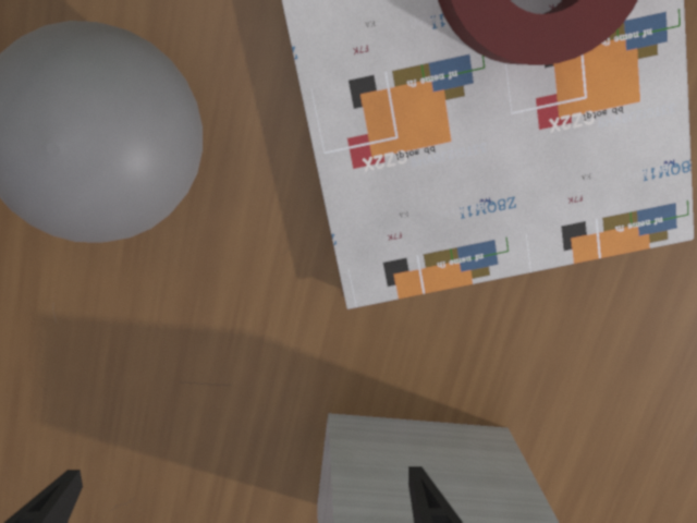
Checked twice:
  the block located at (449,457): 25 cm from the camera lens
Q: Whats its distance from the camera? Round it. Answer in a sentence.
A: That's 25 cm.
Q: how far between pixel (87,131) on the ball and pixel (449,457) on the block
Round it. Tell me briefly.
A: 17 cm
